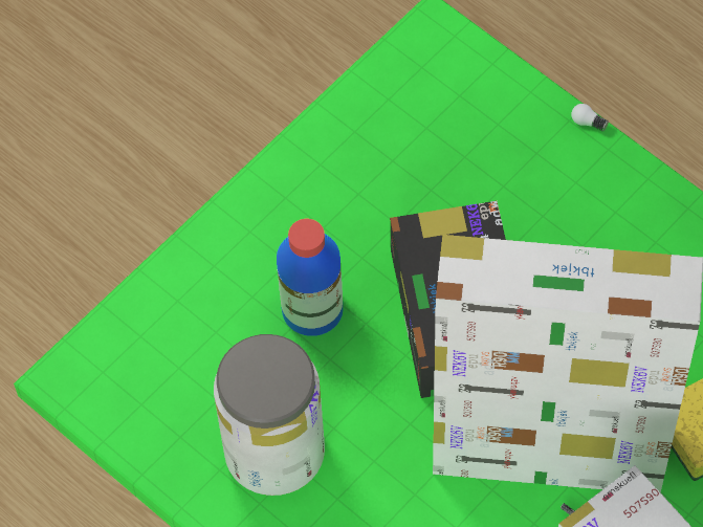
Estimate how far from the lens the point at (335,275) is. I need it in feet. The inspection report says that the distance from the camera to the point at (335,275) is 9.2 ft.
The stated value is 9.2 ft.
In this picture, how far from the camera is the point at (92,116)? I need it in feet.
The camera is 14 ft from the point at (92,116).
